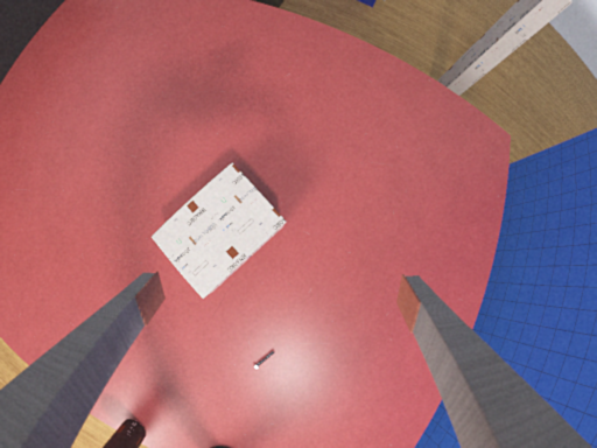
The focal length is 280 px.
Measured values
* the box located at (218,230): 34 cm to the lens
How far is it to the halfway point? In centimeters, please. 17 cm
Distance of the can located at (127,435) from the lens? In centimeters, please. Around 30.2 cm
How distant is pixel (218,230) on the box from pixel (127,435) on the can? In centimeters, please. Around 39.6 cm
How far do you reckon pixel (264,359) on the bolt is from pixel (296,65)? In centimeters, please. Around 52.8 cm
